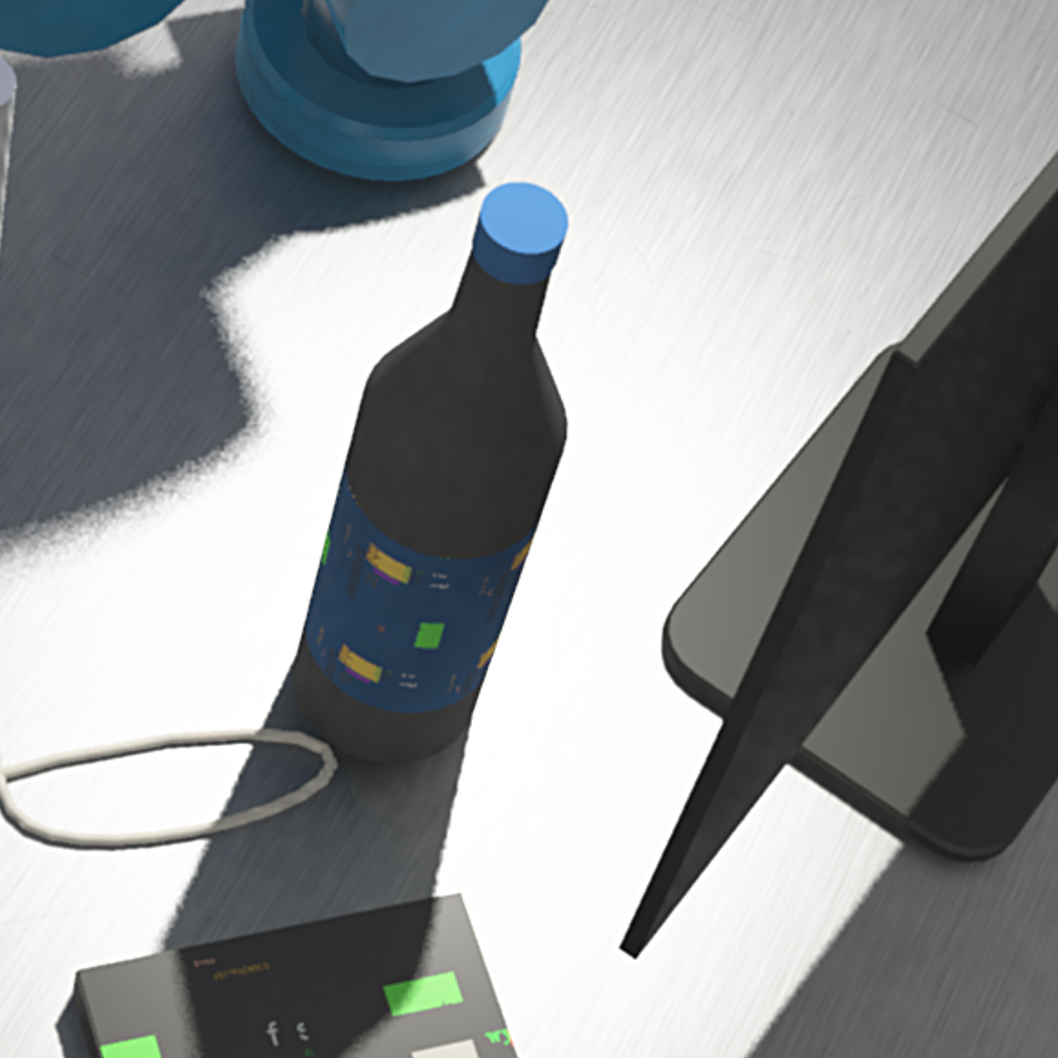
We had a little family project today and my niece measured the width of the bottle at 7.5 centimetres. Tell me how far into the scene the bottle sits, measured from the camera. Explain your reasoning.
Real span ≈ 7.5 cm (your figure)
Endpoints: (350, 438), (546, 503)
Apparent span = √((546 - 350)² + (503 - 438)²) = 206 px
Focal length ≈ 3600 px
Depth = focal length × real span / apparent span = 3600 × 7.5 / 206 = 131.1 cm
